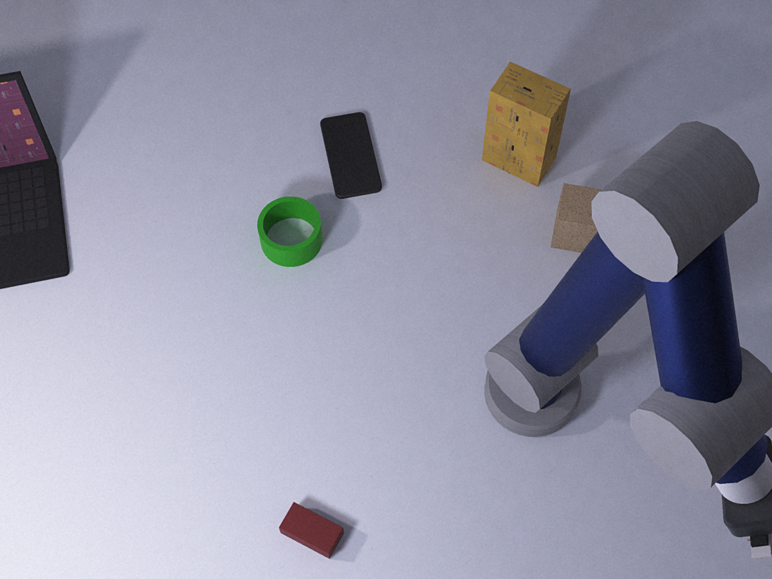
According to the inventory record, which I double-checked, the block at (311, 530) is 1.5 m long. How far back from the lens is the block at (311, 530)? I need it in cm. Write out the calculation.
1.5 m can't be right, so I'll go by the picture.
Real size ≈ 7.7 cm
Opposite edges: (285, 516), (337, 544)
Size in the image = √((337 − 285)² + (544 − 516)²) = 59 px
Focal length ≈ 1140 px
Depth = focal length × real size ÷ size in the image = 1140 × 7.7 ÷ 59 = 148.8 cm
